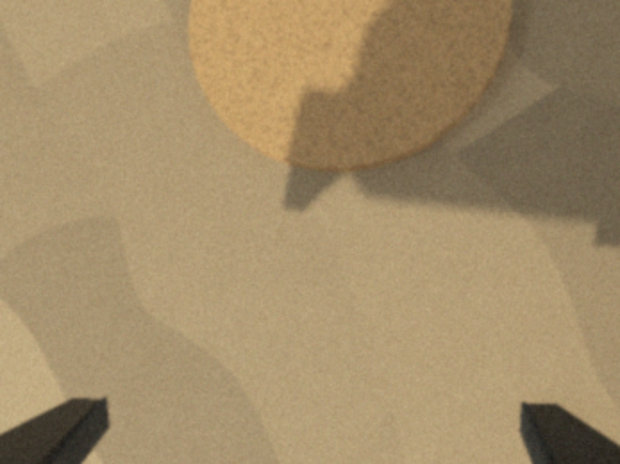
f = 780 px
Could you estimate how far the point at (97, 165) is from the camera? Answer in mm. Looks like 239 millimetres.
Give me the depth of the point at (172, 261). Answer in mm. The camera is 226 millimetres from the point at (172, 261).
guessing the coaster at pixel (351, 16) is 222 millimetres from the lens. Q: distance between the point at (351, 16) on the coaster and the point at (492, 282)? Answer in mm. They're about 86 millimetres apart.
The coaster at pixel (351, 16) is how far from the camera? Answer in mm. Depth: 226 millimetres.
